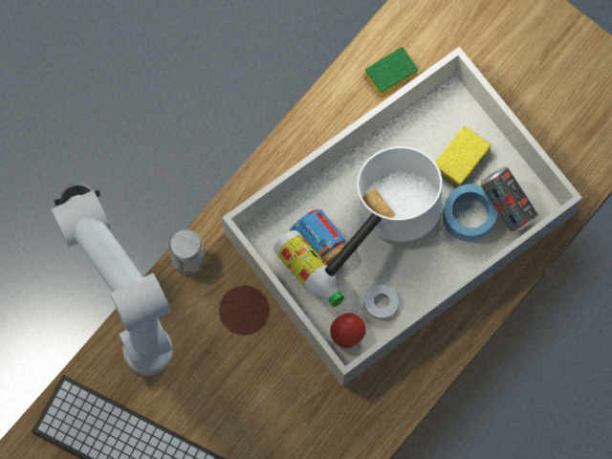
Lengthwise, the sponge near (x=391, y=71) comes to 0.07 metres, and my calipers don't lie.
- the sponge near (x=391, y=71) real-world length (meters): 0.07
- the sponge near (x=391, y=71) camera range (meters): 3.34
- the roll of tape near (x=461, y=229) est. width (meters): 0.08
